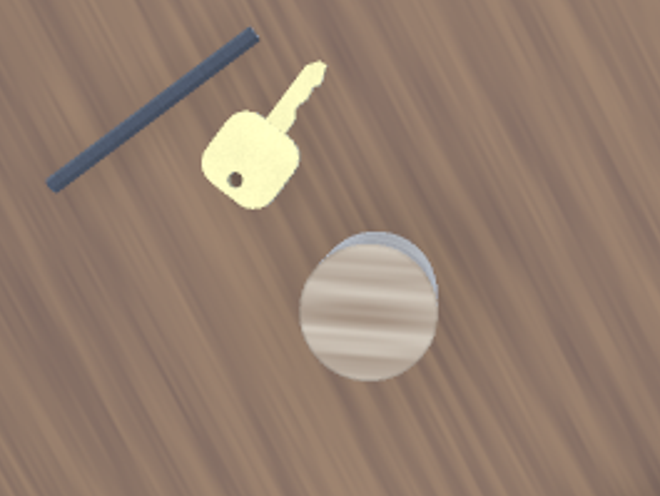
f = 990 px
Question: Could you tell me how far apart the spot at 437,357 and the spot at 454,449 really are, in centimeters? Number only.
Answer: 2.5

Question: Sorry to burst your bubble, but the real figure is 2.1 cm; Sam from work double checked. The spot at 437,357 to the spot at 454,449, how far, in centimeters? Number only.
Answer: 2.1

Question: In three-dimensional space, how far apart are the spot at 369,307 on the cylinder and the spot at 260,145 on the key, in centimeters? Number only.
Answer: 4.7

